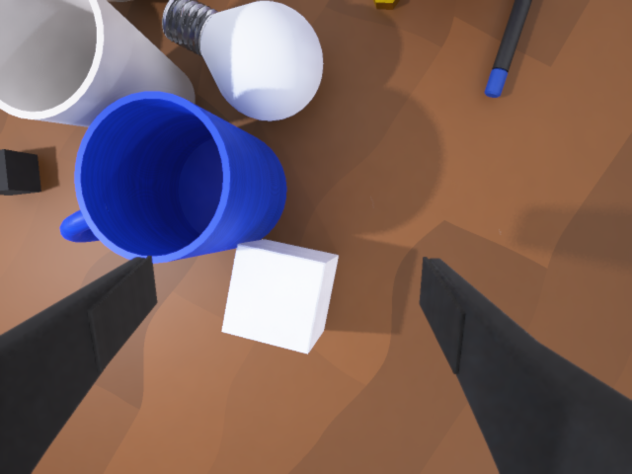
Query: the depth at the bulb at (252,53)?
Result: About 20.5 cm.
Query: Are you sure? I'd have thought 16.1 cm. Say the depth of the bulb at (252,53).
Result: About 20.5 cm.
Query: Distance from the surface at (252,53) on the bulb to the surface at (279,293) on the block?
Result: About 11.6 cm.
